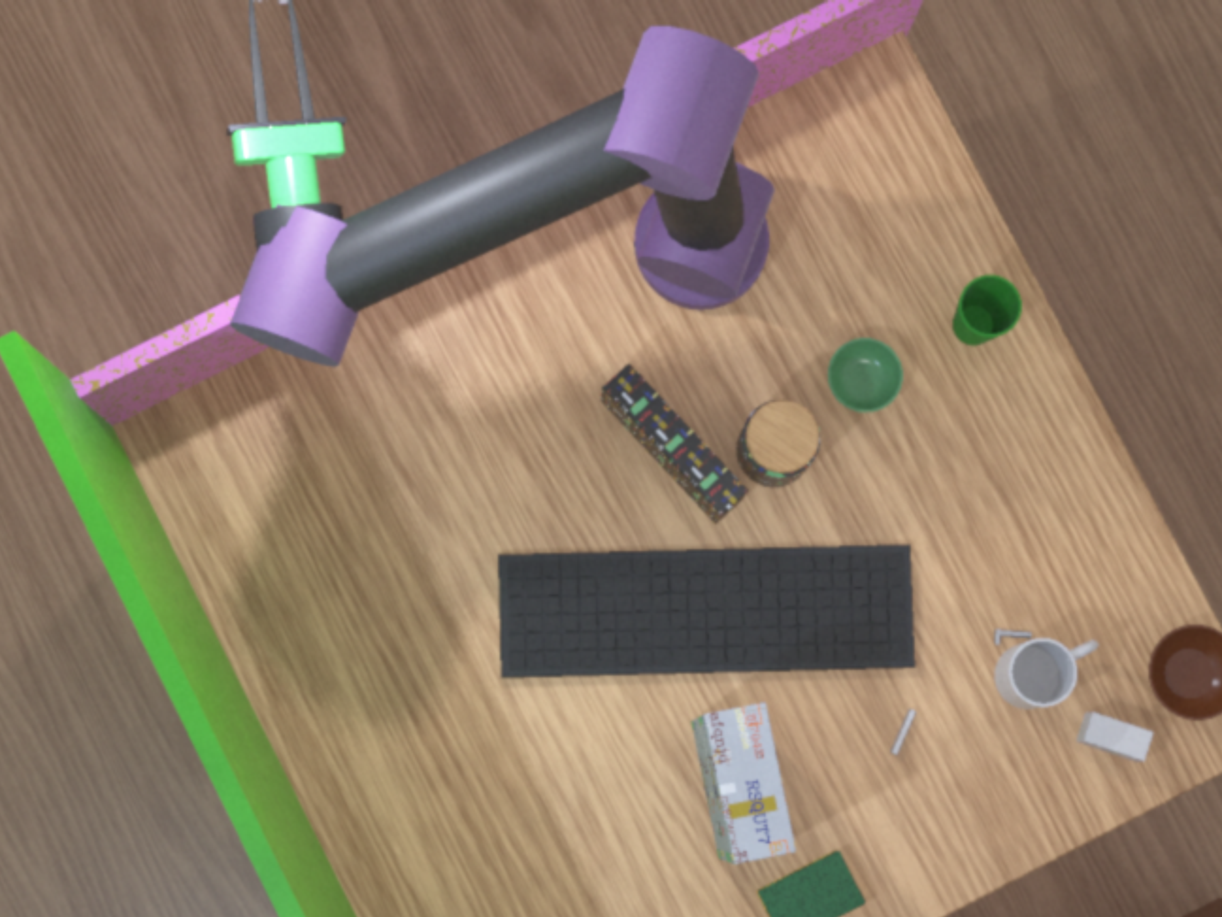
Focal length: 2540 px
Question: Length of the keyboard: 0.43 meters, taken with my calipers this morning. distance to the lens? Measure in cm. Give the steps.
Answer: Physical size = 43.0 cm (your figure)
Opposite edges: (501, 616), (912, 606)
Apparent size = sqrt((912 - 501)**2 + (616 - 606)**2) = 411 px
Depth = focal length * physical size / apparent size = 2540 * 43.0 / 411 = 265.7 cm
